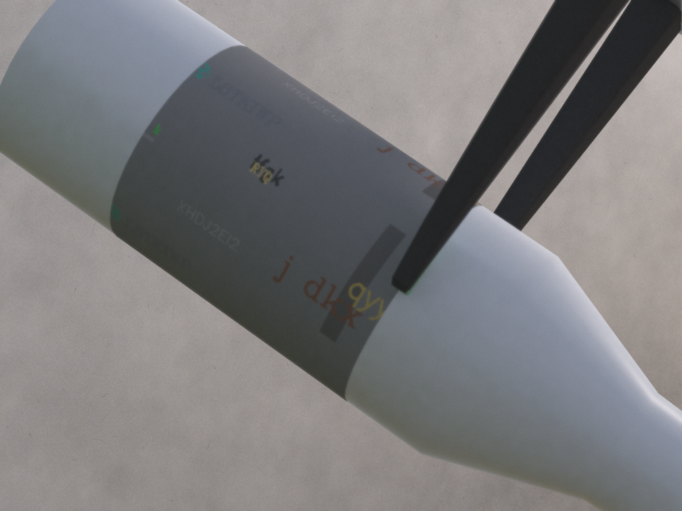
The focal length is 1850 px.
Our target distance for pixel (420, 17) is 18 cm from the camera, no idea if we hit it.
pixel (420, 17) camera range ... 83.3 cm
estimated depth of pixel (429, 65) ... 84.1 cm
